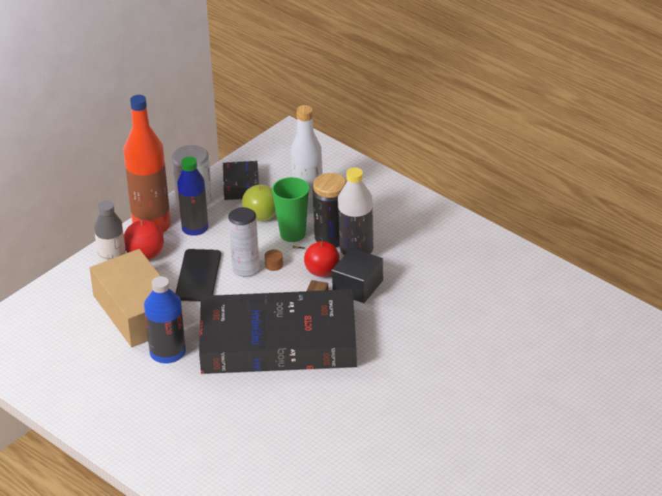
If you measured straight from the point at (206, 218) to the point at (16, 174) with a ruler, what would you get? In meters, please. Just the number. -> 0.42
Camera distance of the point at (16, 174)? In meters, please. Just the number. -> 4.15
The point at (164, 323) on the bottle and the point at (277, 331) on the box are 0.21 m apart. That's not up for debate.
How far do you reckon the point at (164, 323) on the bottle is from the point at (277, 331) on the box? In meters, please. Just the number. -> 0.21
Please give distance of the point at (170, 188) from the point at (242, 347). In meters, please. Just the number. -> 0.92
